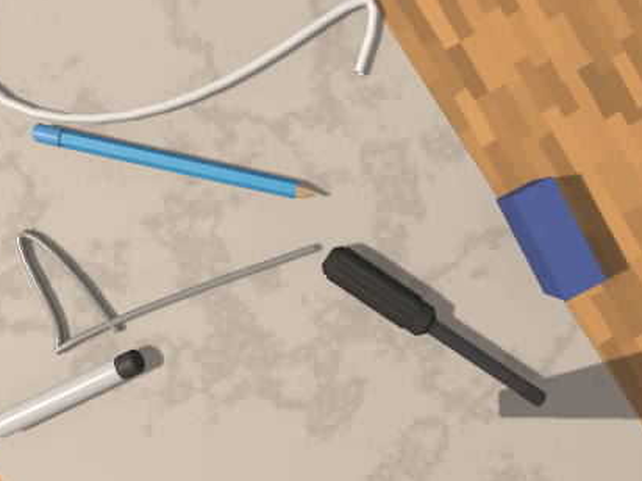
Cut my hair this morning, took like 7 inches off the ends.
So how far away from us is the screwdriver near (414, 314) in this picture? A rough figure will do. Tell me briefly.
Looks like 9 inches.

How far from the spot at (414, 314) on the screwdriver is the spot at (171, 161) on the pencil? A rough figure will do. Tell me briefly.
Around 5 inches, point to point.

